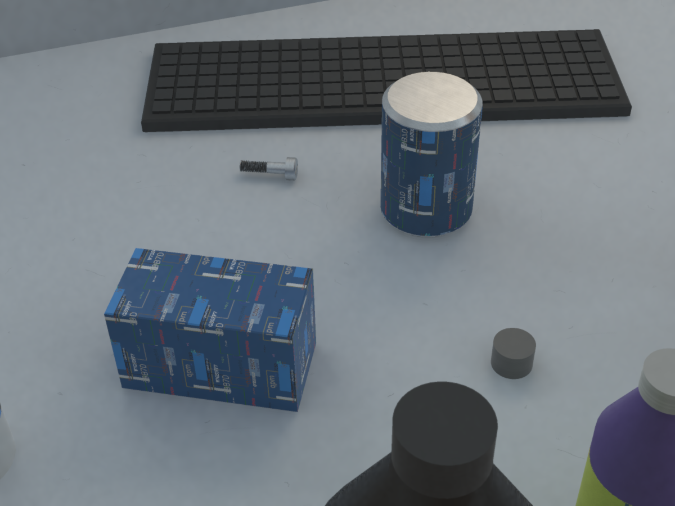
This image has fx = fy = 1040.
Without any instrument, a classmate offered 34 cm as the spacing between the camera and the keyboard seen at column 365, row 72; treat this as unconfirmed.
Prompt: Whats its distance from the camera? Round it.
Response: 96 cm

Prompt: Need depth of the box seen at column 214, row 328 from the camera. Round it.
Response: 65 cm

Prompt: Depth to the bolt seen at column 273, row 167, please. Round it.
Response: 87 cm

